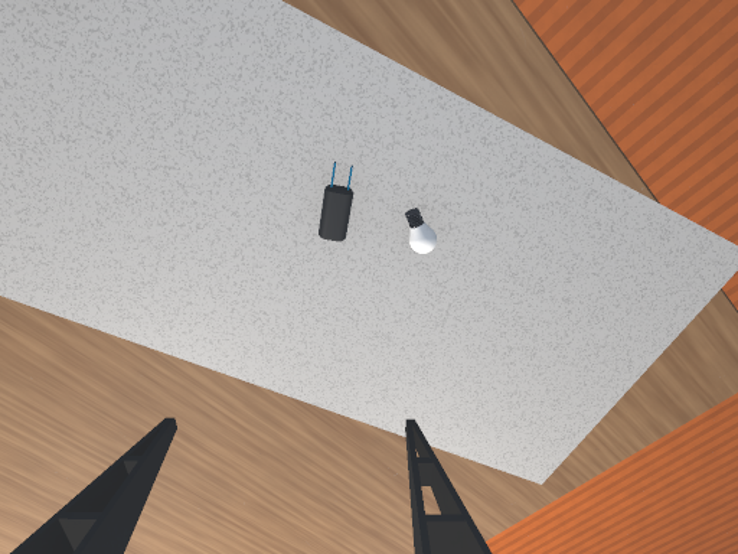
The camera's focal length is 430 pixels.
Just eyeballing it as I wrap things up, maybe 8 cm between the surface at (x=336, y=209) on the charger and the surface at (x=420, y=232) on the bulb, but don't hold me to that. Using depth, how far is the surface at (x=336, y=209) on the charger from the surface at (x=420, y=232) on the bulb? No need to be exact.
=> Approx. 7 cm
